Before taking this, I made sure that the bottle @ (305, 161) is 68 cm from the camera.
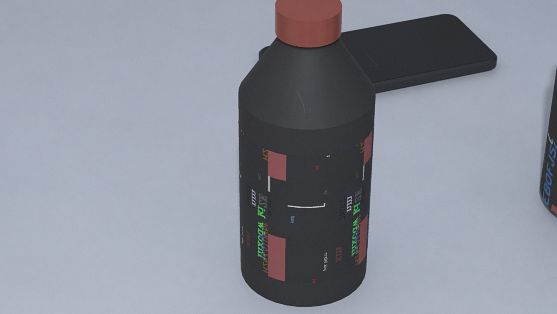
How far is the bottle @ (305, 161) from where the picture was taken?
From what you told me, 68 cm.

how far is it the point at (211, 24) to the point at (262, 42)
I get 4.8 cm.

